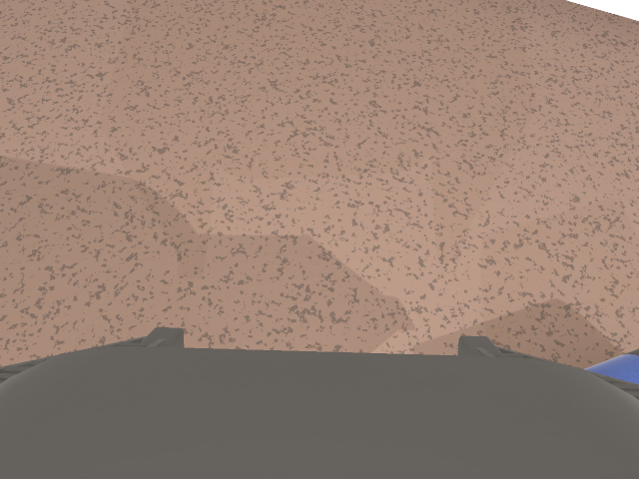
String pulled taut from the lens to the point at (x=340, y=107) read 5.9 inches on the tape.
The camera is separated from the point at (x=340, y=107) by 5.9 inches.
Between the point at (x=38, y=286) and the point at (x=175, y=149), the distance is 1.9 inches.
